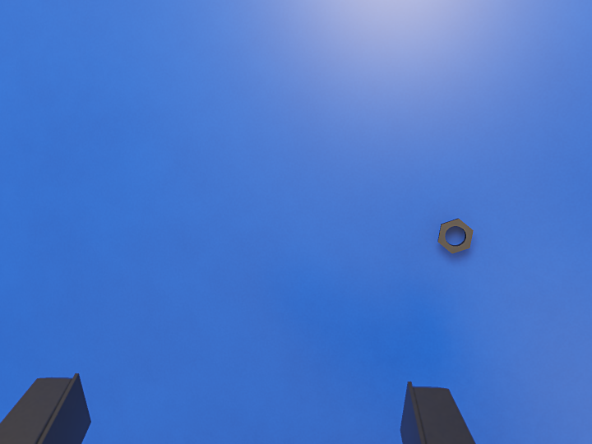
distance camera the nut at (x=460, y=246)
approximately 6.3 inches
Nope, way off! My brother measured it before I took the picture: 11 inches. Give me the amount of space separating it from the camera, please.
11 inches
